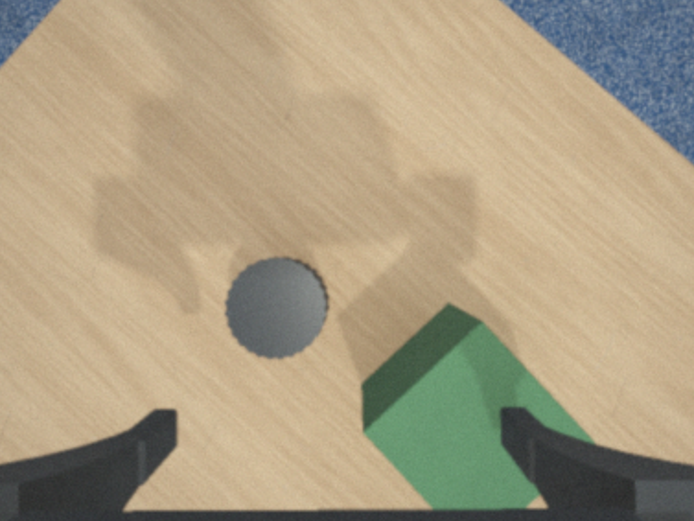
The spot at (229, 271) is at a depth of 0.217 meters.
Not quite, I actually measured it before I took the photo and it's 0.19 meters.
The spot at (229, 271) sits 0.19 meters from the camera.
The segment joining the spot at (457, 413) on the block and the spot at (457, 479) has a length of 0.02 meters.
